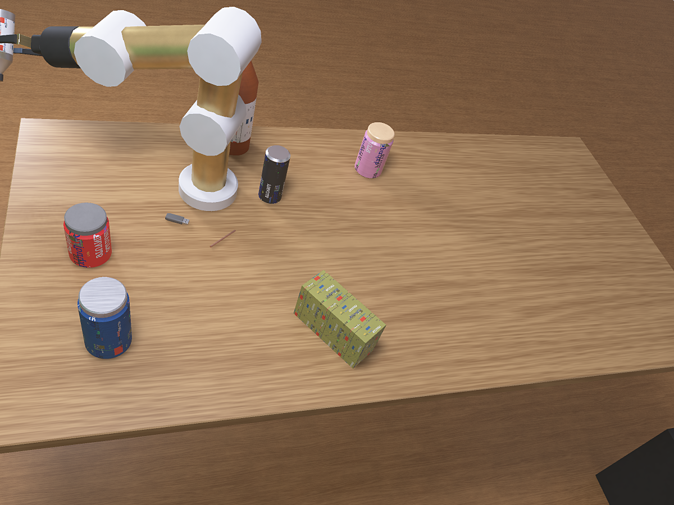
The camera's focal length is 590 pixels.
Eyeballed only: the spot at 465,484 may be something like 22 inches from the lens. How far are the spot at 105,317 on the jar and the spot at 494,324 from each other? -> 30.5 inches
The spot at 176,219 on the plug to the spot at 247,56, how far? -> 15.1 inches
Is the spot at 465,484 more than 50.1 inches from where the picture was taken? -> Yes
